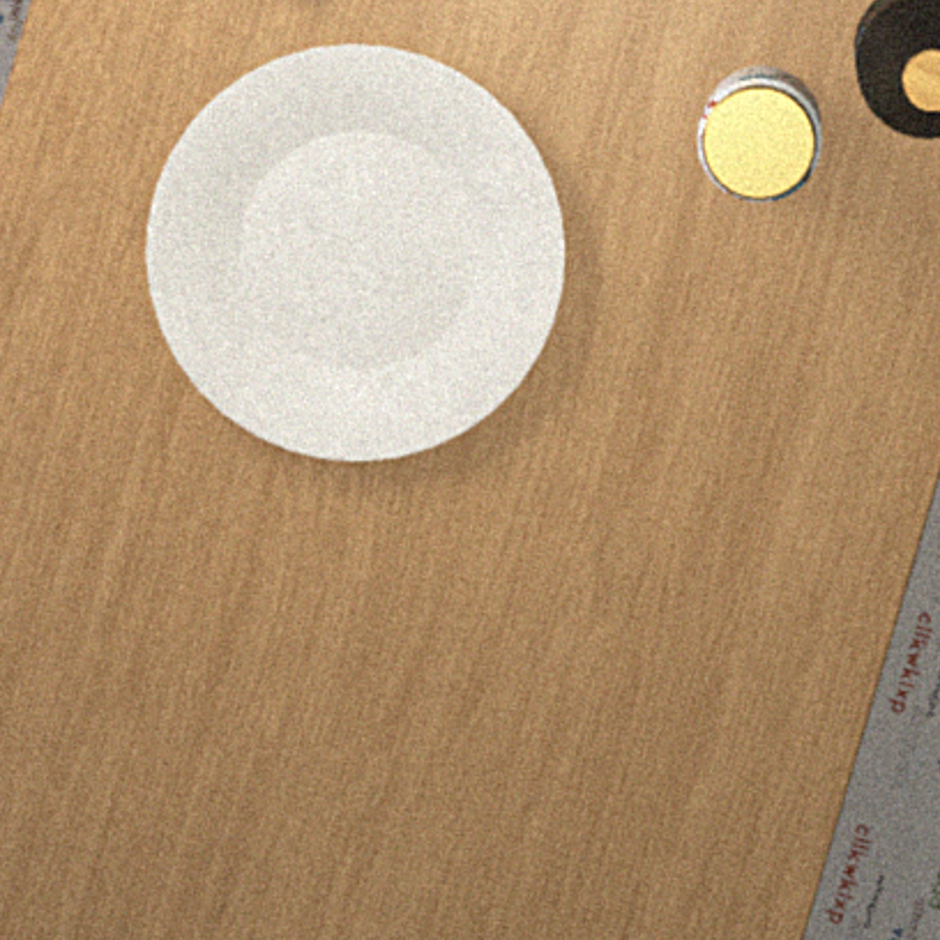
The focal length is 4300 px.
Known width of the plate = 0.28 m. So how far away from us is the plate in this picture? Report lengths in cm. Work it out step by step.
Actual size = 28.0 cm (your figure)
Edge pixels: (169, 345), (540, 159)
Apparent size = √((540 − 169)² + (345 − 159)²) = 415 px
Depth = focal length × actual size ÷ apparent size = 4300 × 28.0 ÷ 415 = 290.1 cm
